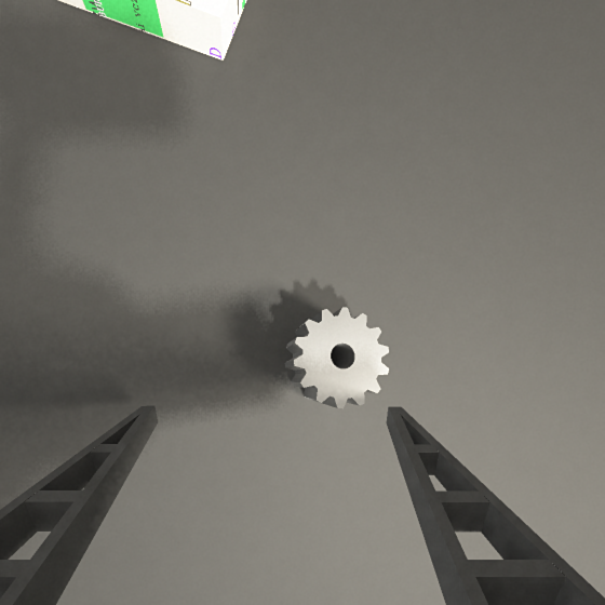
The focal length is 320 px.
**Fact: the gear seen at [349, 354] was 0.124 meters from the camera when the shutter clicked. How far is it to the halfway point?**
It works out to 0.062 meters.

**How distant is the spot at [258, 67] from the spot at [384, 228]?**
0.108 meters

